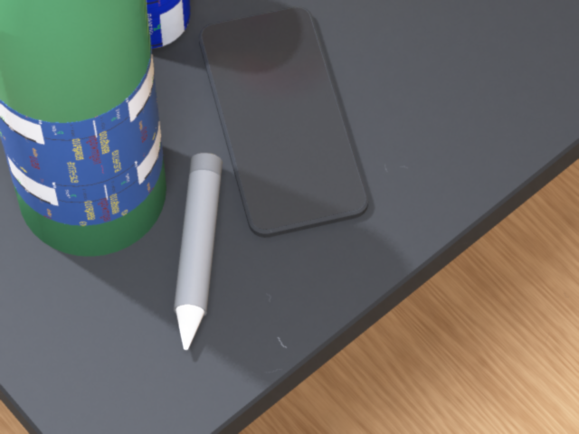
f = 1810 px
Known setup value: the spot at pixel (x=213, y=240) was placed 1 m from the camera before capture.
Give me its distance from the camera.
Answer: No need to estimate: it's 1 m.
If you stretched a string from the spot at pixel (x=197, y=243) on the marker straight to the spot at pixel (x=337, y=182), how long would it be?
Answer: I get 0.09 m.
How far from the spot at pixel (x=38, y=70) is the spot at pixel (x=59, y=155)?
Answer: It comes to 0.081 m.
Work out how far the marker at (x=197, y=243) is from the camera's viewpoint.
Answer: Depth: 0.992 m.
